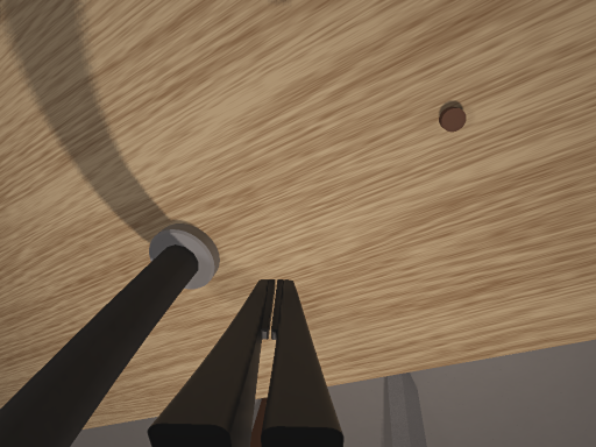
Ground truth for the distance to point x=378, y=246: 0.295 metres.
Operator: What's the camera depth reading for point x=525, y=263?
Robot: 0.277 metres
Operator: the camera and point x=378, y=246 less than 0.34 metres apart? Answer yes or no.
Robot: Yes
